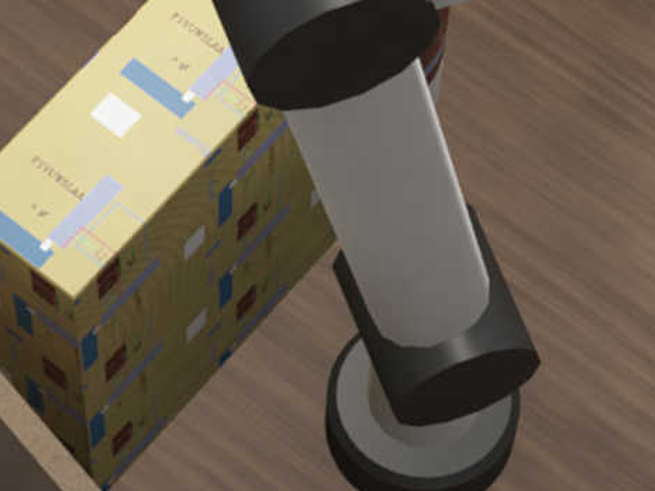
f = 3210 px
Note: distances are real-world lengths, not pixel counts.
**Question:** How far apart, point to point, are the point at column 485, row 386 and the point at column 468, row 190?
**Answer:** 177 mm

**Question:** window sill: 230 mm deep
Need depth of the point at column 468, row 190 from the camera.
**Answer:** 1371 mm

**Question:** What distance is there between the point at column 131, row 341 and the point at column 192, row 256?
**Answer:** 39 mm

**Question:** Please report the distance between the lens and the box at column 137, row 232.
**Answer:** 1132 mm

